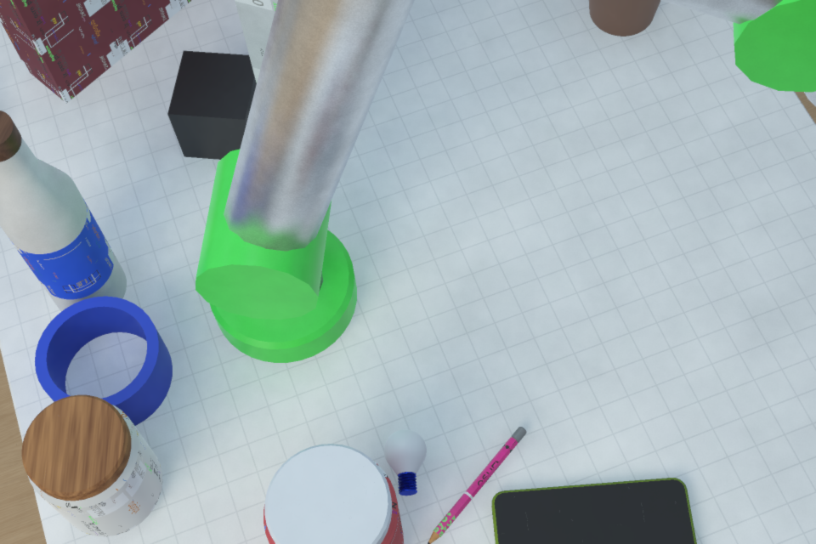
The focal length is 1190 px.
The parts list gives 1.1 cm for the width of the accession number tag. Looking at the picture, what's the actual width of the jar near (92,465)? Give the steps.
Depth: about 82.0 cm
Edges: (51, 506), (132, 425)
Size in pixels = sqrt((132 - 51)^2 + (506 - 425)^2) = 115 px
Actual size = depth * size in pixels / focal length = 82.0 * 115 / 1190 = 7.9 cm
